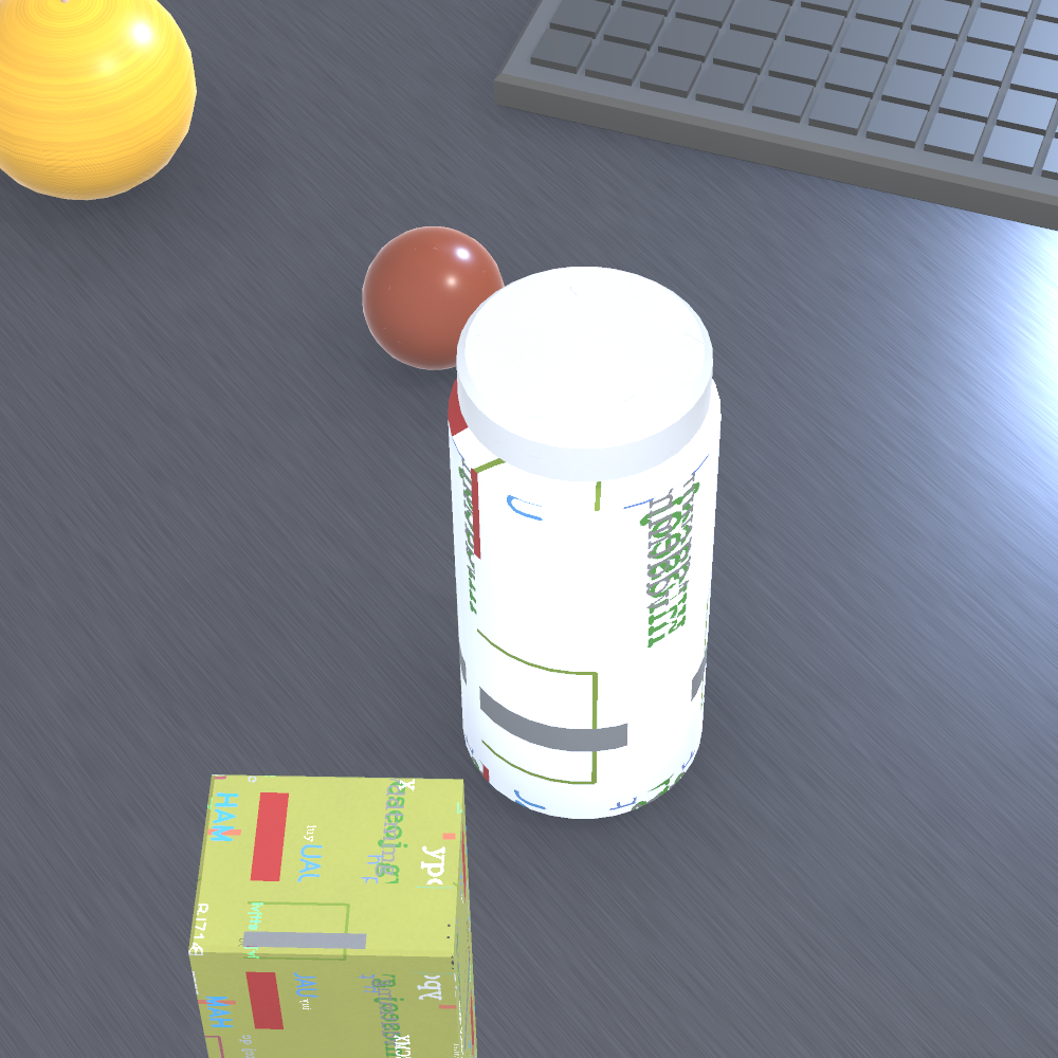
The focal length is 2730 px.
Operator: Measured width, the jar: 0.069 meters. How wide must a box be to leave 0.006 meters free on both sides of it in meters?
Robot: 0.081 meters
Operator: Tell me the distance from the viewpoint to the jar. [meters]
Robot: 0.695 meters
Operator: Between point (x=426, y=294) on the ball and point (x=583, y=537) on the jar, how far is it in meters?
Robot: 0.208 meters
